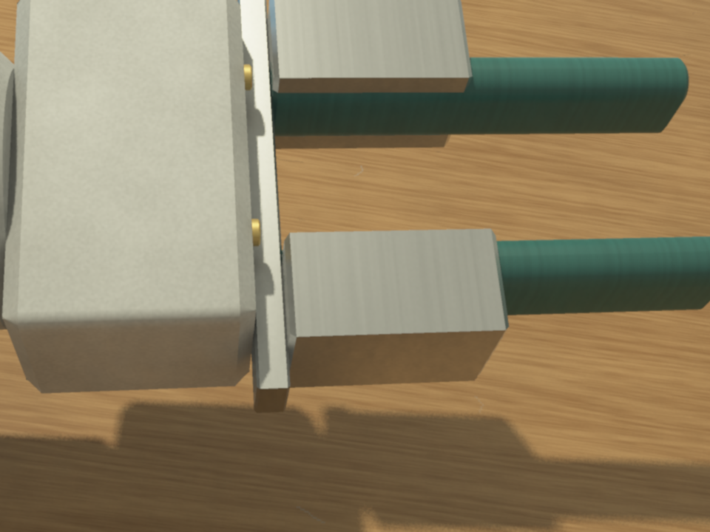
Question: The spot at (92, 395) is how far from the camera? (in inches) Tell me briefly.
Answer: The spot at (92, 395) is at a depth of 11.7 inches.

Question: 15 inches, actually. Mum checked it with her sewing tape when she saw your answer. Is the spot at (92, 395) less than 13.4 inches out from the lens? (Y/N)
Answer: N.

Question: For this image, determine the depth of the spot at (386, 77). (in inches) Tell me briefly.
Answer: The camera is separated from the spot at (386, 77) by 11.8 inches.

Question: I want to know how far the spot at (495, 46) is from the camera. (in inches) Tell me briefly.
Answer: Relative to the camera, the spot at (495, 46) sits at a depth of 24.5 inches.

